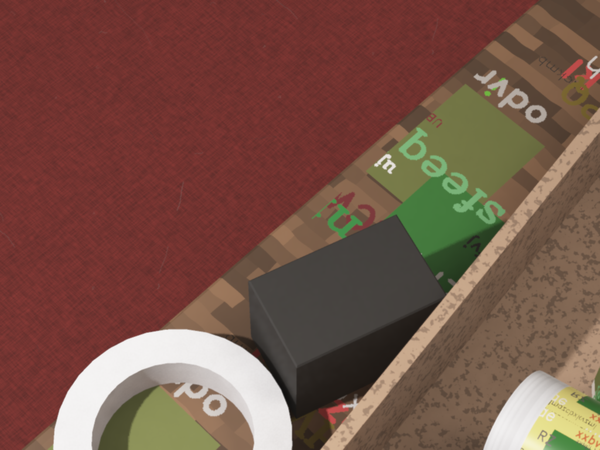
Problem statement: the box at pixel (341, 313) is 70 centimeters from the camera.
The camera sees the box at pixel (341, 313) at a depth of 70 centimeters.
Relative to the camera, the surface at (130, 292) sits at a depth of 149 centimeters.
